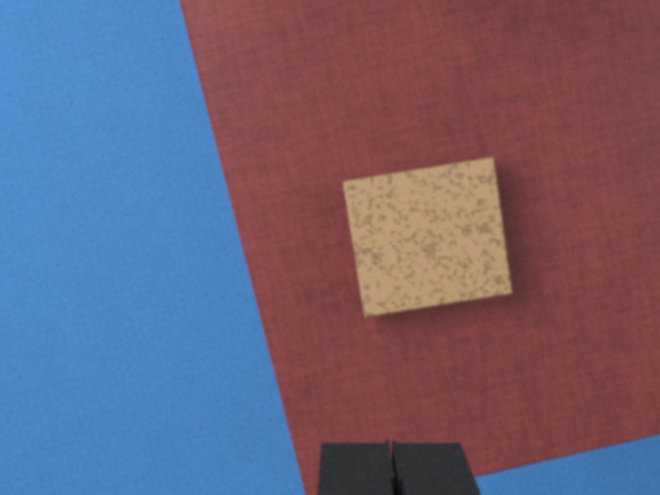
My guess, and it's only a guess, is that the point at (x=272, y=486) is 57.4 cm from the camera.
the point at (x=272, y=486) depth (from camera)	116.7 cm
